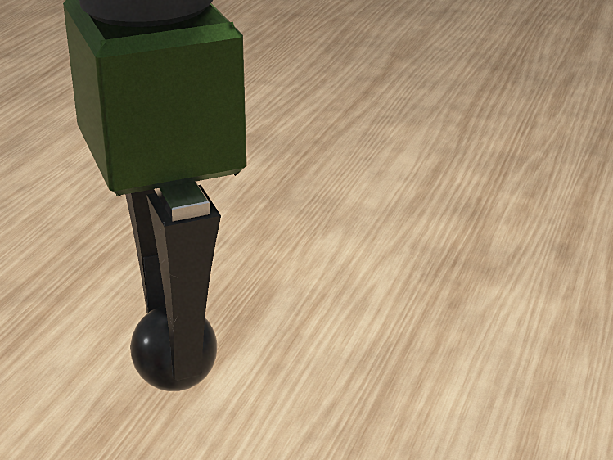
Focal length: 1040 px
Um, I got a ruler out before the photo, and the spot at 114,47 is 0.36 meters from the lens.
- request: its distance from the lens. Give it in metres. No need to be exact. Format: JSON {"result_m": 0.36}
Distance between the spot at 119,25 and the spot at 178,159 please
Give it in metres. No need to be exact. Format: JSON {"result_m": 0.05}
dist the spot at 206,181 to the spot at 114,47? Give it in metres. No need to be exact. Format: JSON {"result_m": 0.62}
